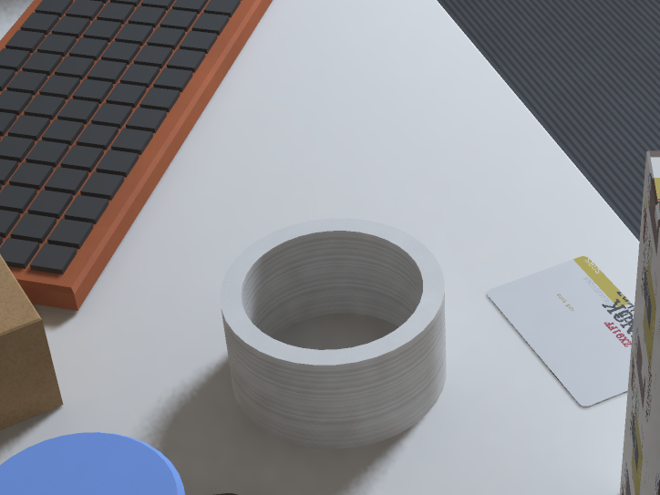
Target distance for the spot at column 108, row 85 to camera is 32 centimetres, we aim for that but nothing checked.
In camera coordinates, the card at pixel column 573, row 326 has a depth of 70.9 centimetres.
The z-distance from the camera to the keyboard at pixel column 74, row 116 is 83.4 centimetres.
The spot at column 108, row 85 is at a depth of 85.5 centimetres.
